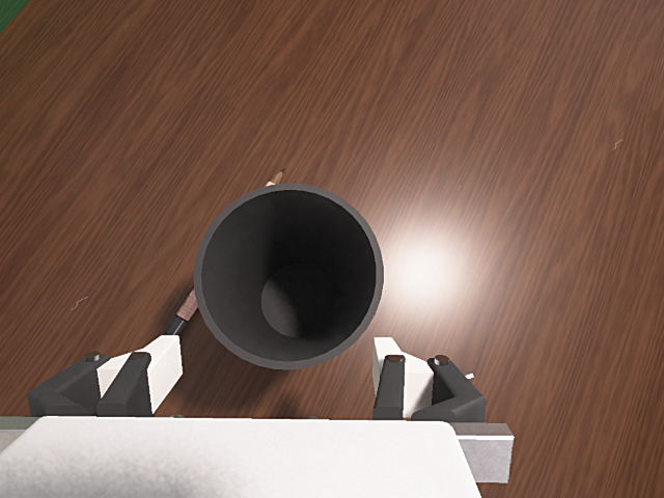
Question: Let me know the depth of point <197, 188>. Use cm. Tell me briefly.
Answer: Somewhere near 27.1cm.

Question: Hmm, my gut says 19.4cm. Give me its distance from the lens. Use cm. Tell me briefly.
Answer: Estimated at 27.1cm.

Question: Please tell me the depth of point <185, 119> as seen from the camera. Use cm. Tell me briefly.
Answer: Roughly 28.3cm.

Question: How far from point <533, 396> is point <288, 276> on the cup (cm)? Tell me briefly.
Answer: Just about 16.9cm.

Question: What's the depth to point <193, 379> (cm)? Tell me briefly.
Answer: About 24.2cm from the camera.

